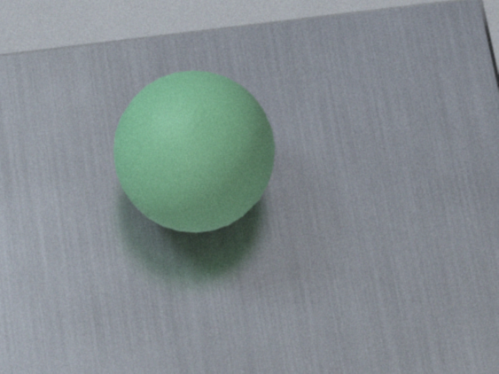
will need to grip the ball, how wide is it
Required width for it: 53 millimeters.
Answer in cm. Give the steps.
Depth: about 78.9 cm
Edges: (136, 207), (250, 94)
Apparent size = sqrt((250 - 136)^2 + (207 - 94)^2) = 161 px
Focal length: about 2270 px
Actual size = depth * apparent size / focal length = 78.9 * 161 / 2270 = 5.6 cm
